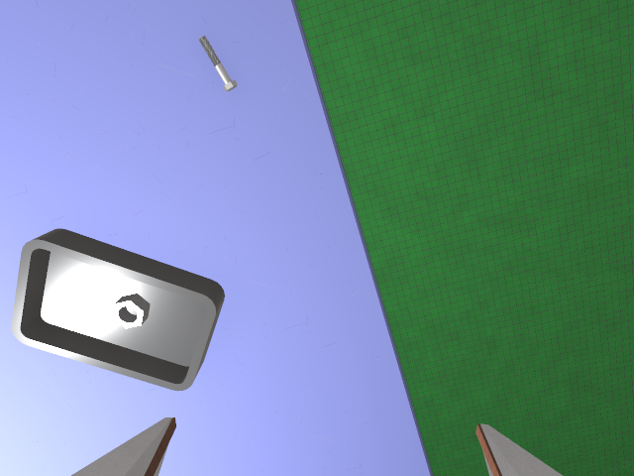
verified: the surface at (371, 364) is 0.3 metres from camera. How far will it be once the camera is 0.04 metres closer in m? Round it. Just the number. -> 0.26
